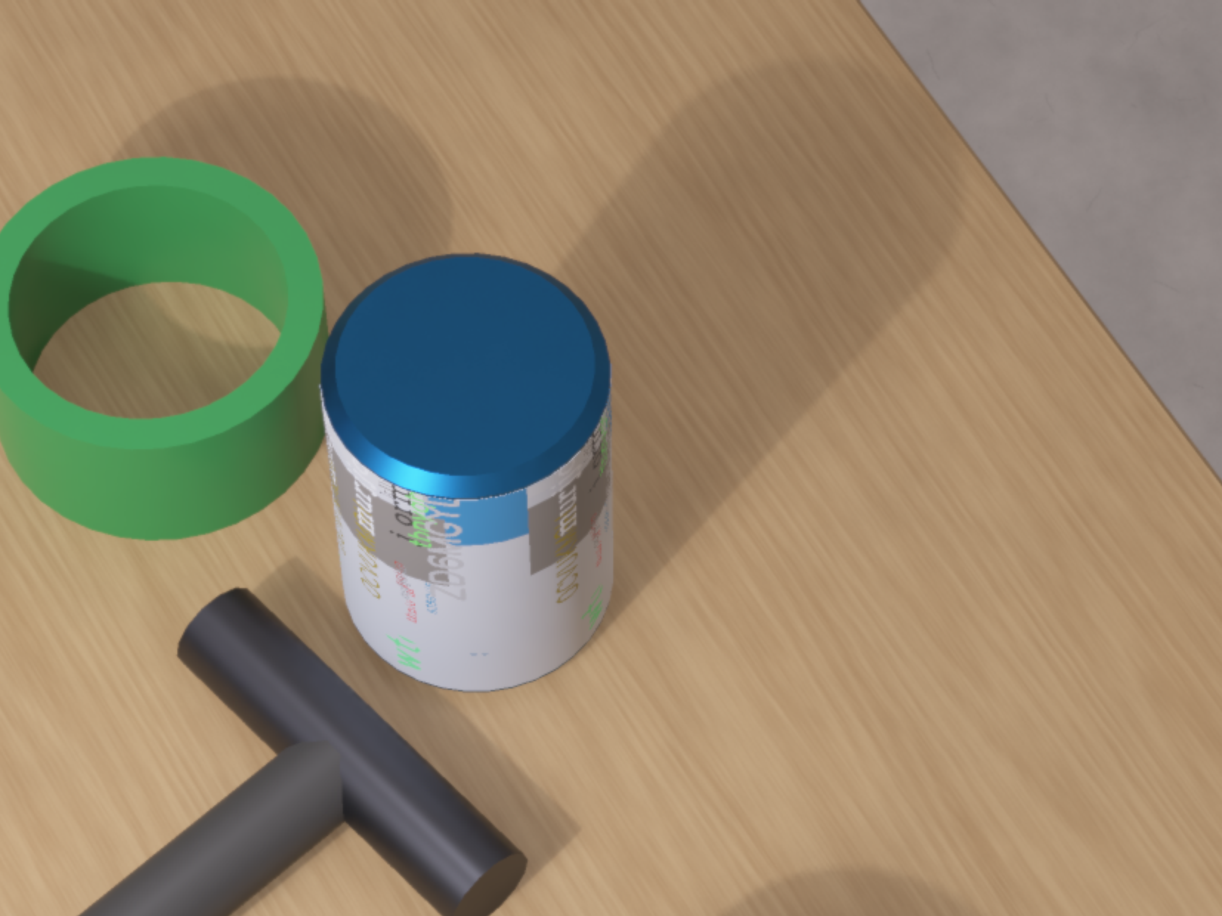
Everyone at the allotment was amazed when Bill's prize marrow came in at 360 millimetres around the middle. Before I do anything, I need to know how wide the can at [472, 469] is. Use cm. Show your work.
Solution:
Depth ~ 118.2 cm
Opposite edges: (329, 473), (610, 470)
Size in pixels = sqrt((610 - 329)**2 + (473 - 470)**2) = 281 px
Focal length ~ 4610 px
Physical size = depth * size in pixels / focal length = 118.2 * 281 / 4610 = 7.2 cm
